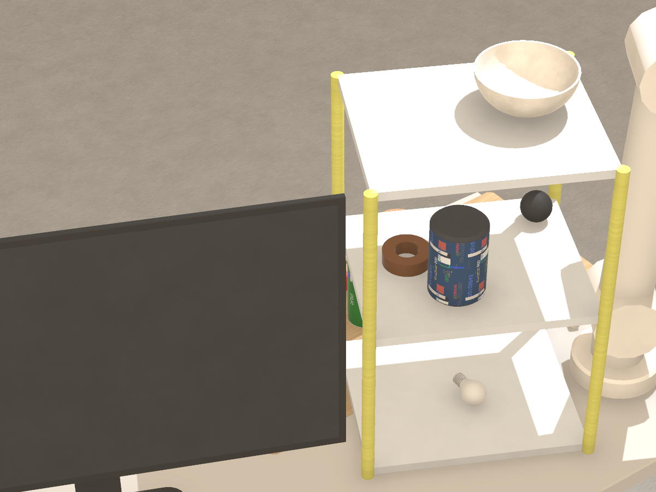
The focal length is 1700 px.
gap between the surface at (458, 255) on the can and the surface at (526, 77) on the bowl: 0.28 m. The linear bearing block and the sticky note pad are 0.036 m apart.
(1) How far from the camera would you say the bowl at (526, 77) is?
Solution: 2.47 m
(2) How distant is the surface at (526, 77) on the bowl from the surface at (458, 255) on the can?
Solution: 0.28 m
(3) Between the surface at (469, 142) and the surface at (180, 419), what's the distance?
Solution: 0.55 m
